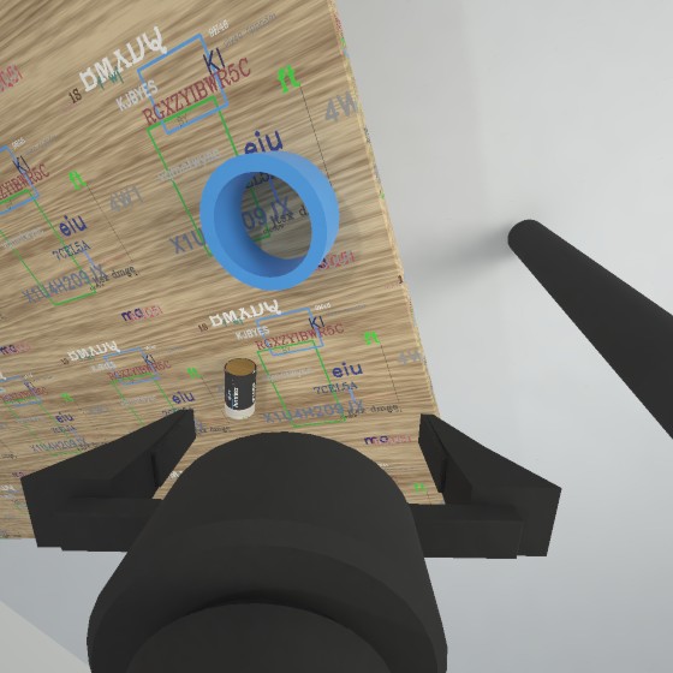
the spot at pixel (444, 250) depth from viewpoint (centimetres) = 99.2
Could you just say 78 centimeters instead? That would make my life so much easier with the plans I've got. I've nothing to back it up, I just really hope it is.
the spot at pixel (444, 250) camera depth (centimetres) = 99.2
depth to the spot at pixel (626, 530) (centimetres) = 138.6
